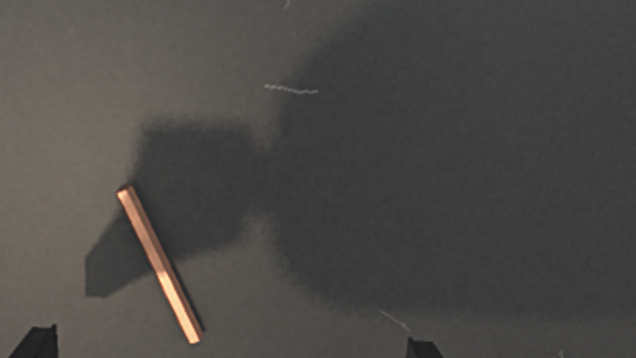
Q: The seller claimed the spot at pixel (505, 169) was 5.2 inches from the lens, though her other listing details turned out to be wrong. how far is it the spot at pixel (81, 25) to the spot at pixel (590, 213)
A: 5.3 inches
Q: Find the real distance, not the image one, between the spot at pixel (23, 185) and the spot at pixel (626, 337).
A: 6.4 inches
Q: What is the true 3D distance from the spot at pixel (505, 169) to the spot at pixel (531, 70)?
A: 1 inch
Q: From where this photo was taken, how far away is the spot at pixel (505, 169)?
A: 6.6 inches
